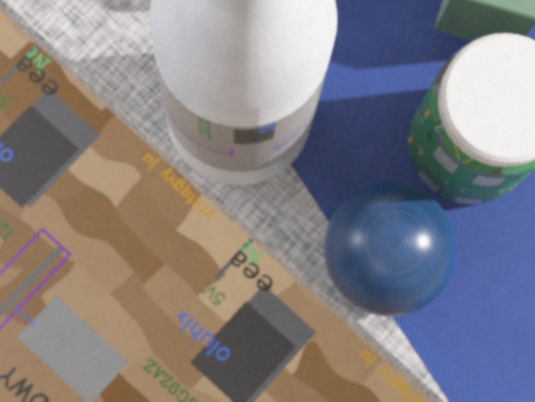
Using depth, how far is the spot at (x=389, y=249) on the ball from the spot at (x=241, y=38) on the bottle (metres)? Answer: 0.187 metres.
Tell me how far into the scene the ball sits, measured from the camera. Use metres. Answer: 0.719 metres.
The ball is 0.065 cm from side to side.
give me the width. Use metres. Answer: It looks closer to 0.065 metres, so I'd double-check that 0.065 cm.
